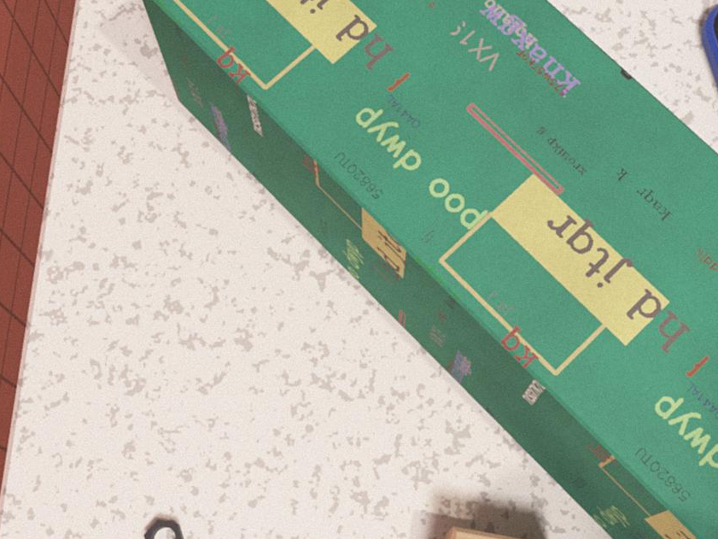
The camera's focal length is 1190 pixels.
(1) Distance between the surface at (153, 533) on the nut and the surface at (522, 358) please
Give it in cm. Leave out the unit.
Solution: 12.1
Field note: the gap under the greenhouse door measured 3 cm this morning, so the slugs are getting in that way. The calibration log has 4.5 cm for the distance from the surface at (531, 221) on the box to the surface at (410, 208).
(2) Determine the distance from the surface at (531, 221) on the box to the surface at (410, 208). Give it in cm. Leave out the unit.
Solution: 4.5
